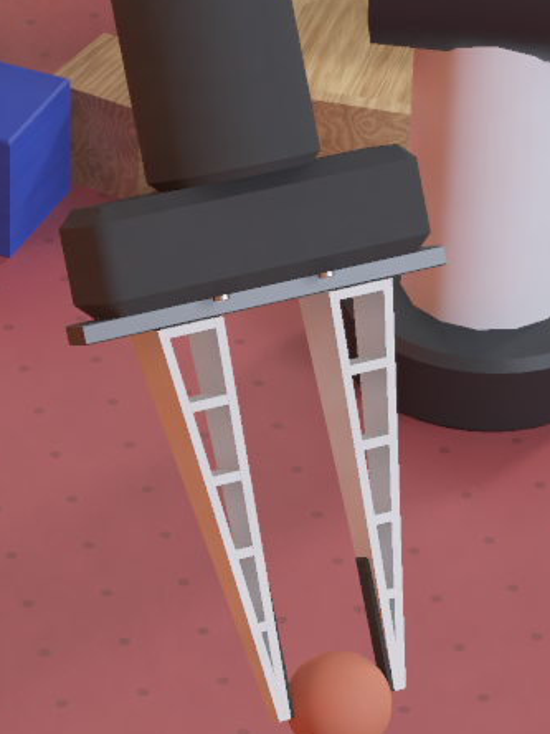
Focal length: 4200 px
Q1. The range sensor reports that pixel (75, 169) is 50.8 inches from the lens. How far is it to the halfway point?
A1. 25.4 inches

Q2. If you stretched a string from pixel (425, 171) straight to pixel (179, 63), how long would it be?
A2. approximately 12.4 inches

